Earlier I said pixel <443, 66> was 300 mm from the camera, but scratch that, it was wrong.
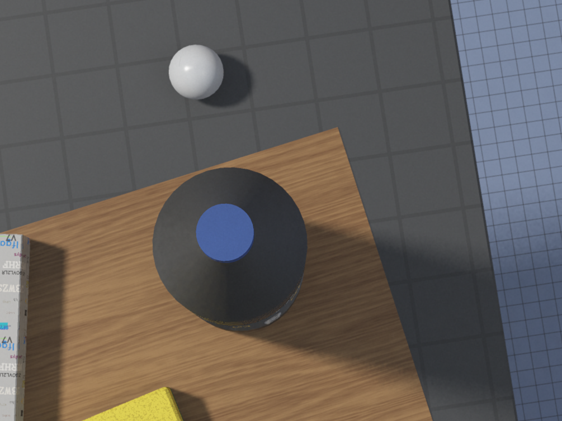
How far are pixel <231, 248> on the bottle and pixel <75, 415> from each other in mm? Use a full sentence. Between pixel <231, 248> on the bottle and pixel <75, 415>, the distance is 346 mm.
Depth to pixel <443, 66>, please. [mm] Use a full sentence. The scene depth at pixel <443, 66> is 1192 mm.
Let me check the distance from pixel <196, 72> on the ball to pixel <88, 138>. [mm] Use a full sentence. A straight line from pixel <196, 72> on the ball to pixel <88, 138> would be 96 mm long.
